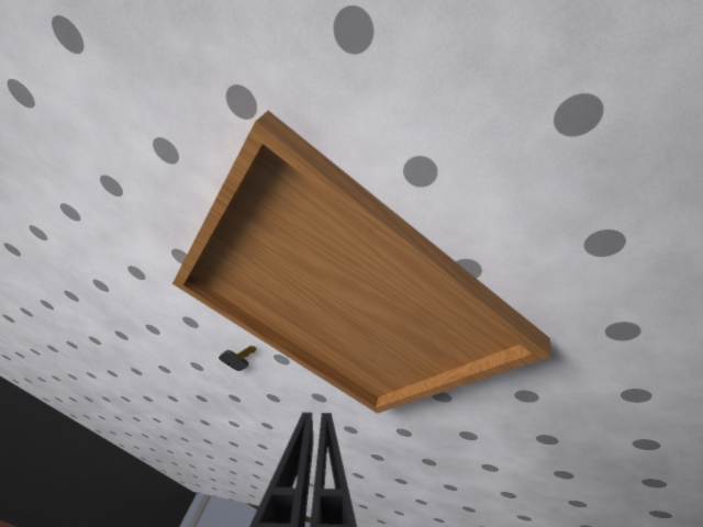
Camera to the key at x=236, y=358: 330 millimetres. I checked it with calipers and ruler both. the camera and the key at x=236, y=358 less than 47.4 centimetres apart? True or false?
true
